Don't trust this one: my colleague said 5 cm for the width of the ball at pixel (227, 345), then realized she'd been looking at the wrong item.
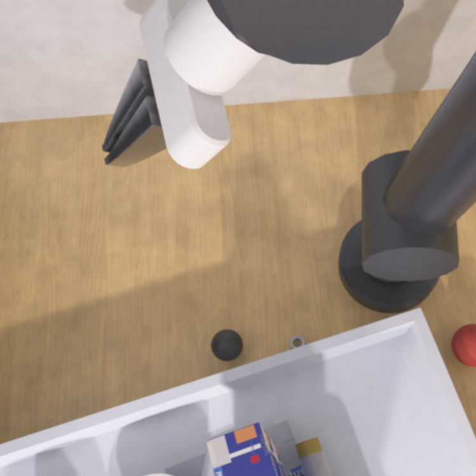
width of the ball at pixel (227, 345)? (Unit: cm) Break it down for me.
Distance from the camera: about 72.2 cm
Edges: (215, 356), (238, 334)
Apparent size = sqrt((238 - 215)^2 + (356 - 334)^2) = 32 px
Focal length: about 550 px
Physical size = distance from the camera * apparent size / focal length = 72.2 * 32 / 550 = 4.2 cm
